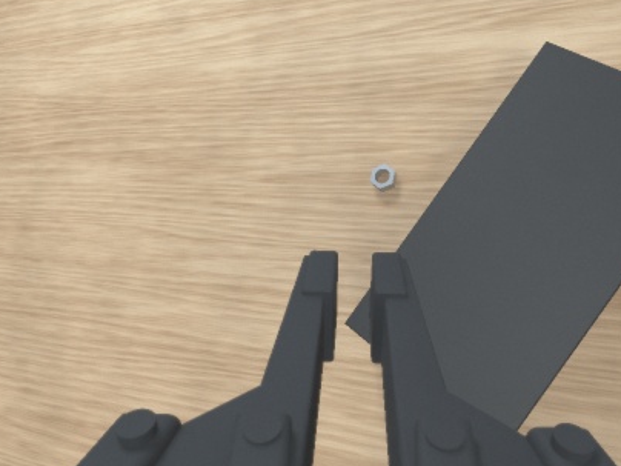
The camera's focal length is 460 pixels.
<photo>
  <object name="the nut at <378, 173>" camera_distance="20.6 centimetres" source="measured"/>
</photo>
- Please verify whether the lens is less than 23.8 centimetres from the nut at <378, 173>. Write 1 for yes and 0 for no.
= 1
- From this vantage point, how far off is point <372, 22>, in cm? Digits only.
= 23
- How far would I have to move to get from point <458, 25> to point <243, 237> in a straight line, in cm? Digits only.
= 14.3
